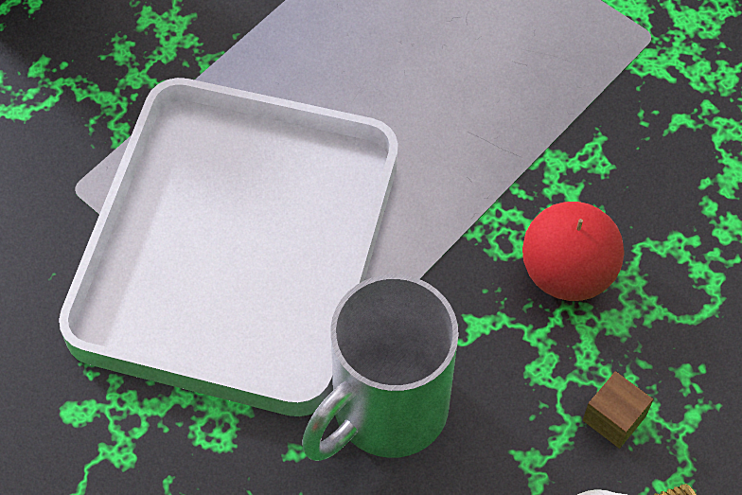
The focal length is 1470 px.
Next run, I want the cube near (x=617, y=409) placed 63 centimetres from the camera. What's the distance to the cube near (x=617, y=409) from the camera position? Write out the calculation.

Actual size ~ 2.9 cm
Edges: (596, 393), (638, 425)
Size in the image = sqrt((638 - 596)**2 + (425 - 393)**2) = 53 px
Depth = focal length * actual size / size in the image = 1470 * 2.9 / 53 = 80.4 cm
